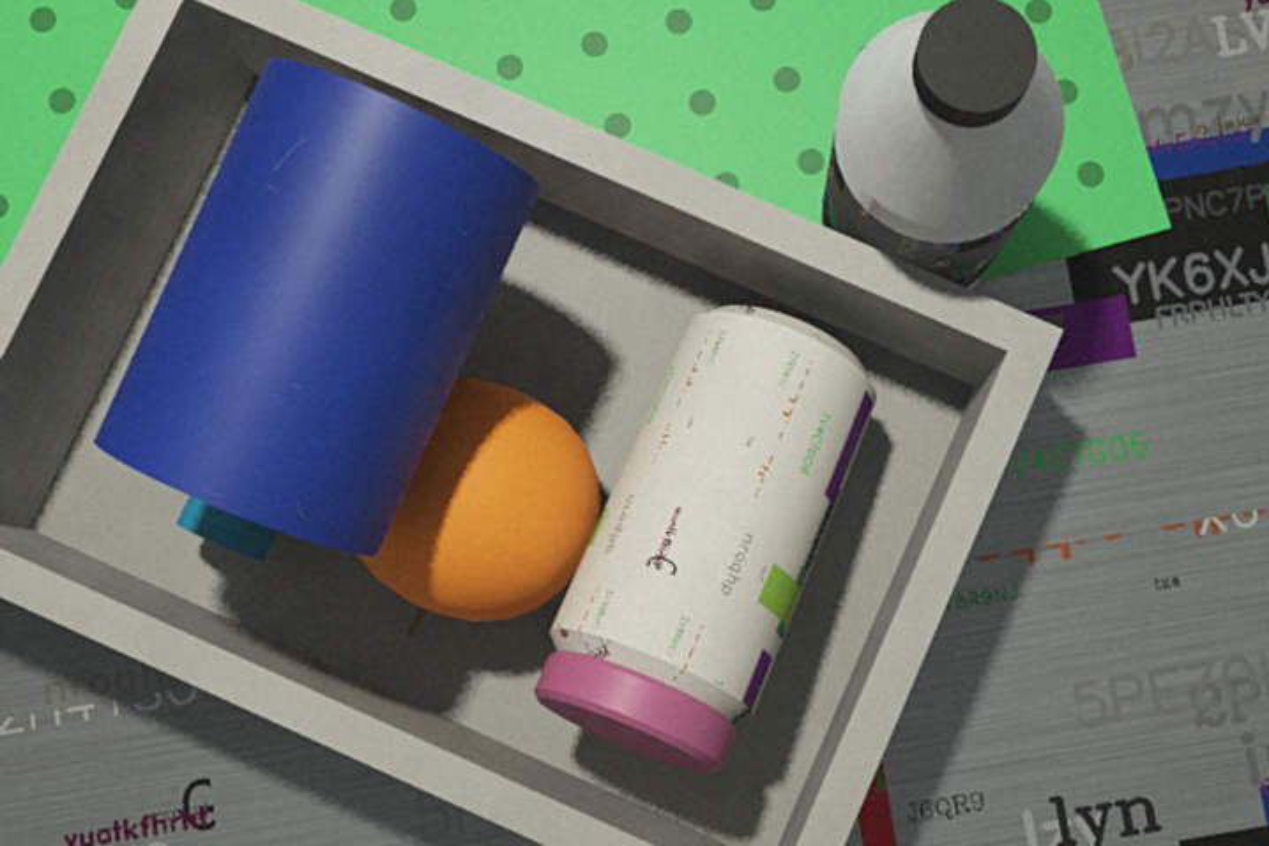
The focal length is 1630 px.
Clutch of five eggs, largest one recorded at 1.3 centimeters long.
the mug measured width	7.7 centimeters.
